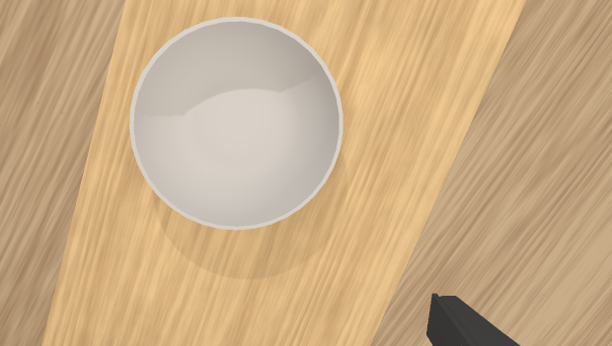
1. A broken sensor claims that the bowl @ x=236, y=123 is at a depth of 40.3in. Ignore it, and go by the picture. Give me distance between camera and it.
14.1in
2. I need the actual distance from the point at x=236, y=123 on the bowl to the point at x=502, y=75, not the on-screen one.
9.1in
